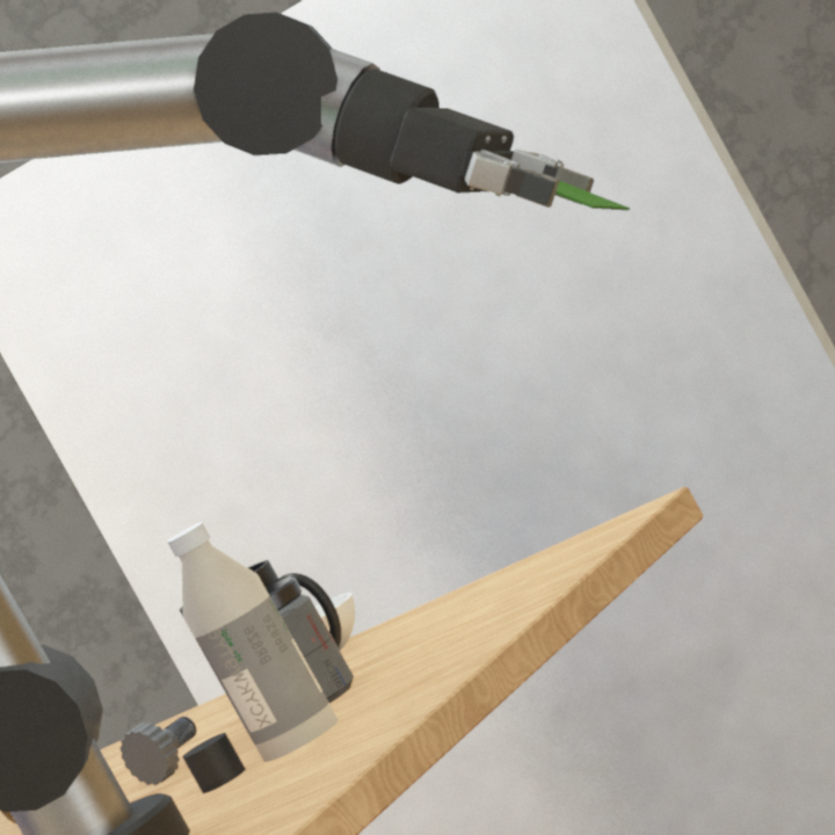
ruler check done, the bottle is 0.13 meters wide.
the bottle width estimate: 0.13 meters.
